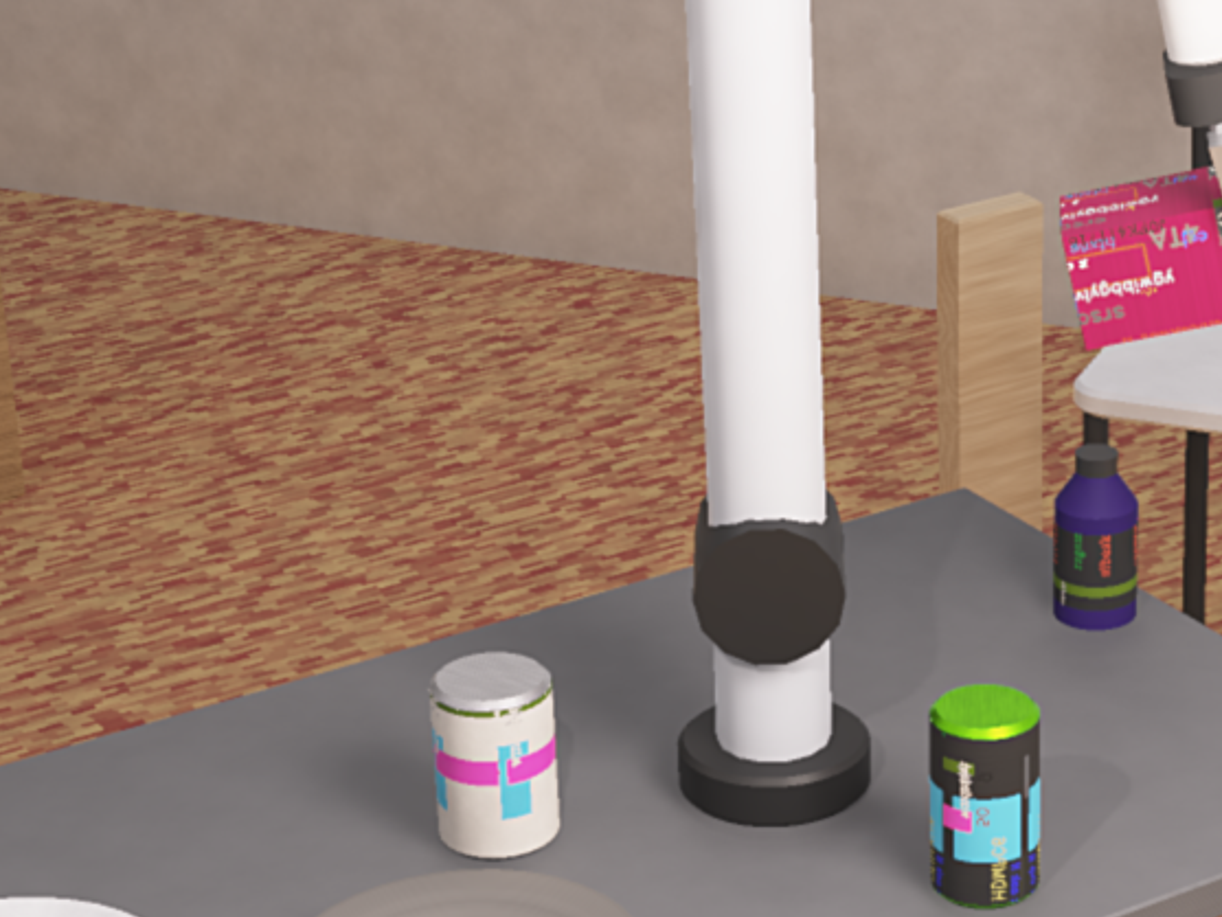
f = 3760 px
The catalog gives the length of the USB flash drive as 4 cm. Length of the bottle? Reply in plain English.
The longest visible dimension of the bottle is 13 cm.
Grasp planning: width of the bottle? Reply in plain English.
The width of the bottle is 6 cm.
